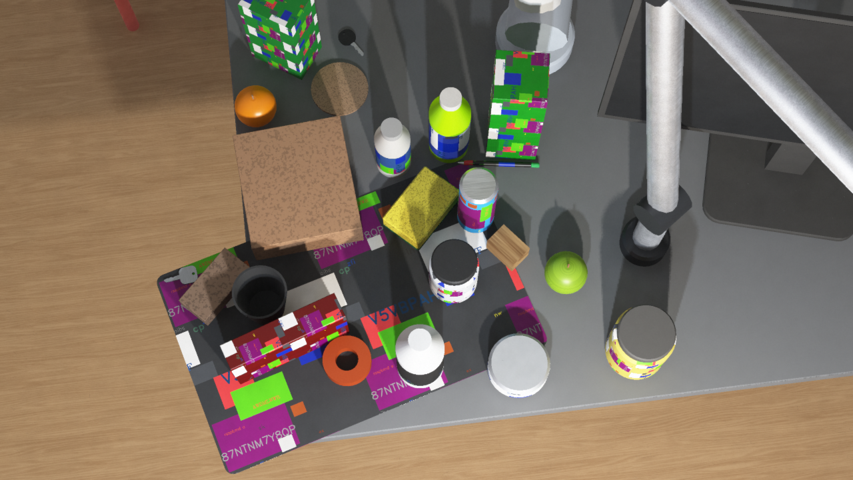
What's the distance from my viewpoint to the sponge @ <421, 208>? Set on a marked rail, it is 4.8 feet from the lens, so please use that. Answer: 4.8 feet
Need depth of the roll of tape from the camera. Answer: 4.7 feet
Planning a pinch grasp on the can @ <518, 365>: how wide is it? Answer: 0.2 feet
